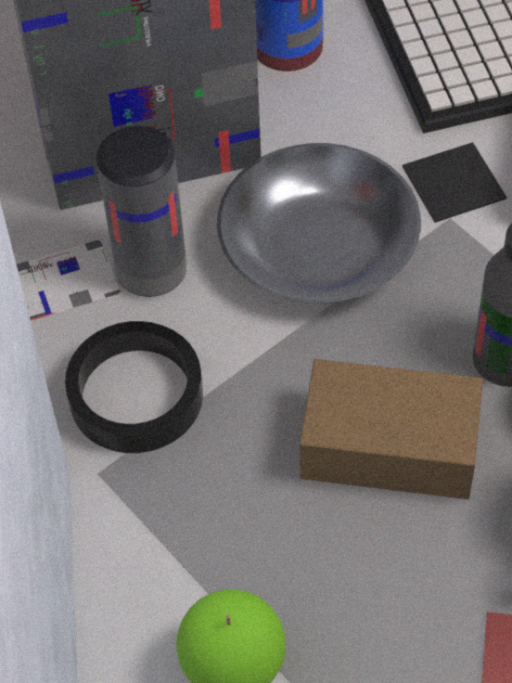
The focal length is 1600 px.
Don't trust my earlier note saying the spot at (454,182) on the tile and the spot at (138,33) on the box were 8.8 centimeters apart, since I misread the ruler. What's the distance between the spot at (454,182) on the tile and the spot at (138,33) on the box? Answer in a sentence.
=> Measured in 3D, the distance from the spot at (454,182) on the tile to the spot at (138,33) on the box is 27.9 centimeters.
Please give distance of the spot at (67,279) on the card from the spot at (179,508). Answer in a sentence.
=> As the crow flies, the spot at (67,279) on the card to the spot at (179,508) is 21.3 centimeters.
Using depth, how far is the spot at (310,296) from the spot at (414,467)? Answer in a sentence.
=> Taking depth into account, the spot at (310,296) and the spot at (414,467) are 17 centimeters apart.
